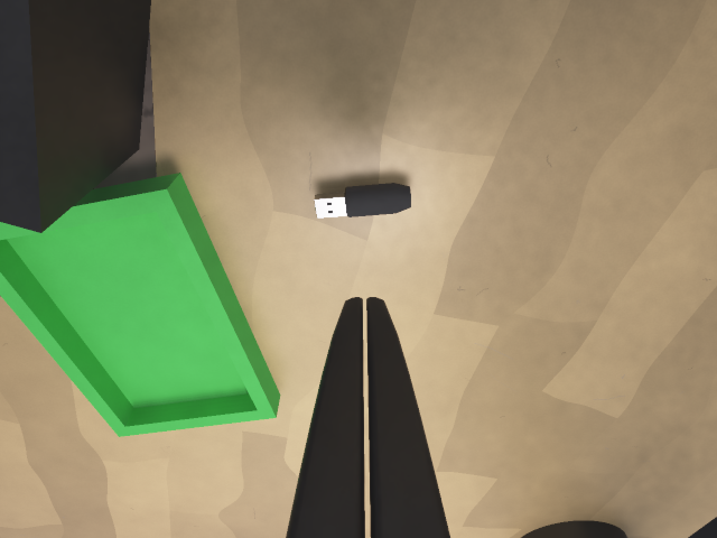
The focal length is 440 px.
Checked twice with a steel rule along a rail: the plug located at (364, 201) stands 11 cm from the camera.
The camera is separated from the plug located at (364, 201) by 11 cm.
